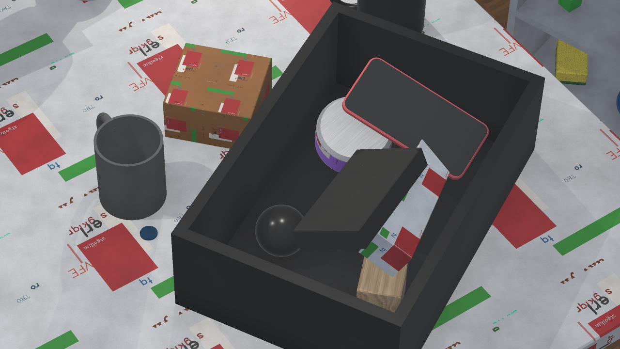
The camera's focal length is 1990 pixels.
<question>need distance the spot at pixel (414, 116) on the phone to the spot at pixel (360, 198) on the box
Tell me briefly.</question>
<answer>About 16 cm.</answer>
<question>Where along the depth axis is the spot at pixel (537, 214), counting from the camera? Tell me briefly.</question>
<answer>Roughly 222 cm.</answer>
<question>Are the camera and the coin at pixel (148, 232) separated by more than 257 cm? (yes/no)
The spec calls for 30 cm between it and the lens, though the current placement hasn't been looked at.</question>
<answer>no</answer>
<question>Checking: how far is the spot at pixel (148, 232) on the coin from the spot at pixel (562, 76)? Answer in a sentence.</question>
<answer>That's roughly 152 cm.</answer>
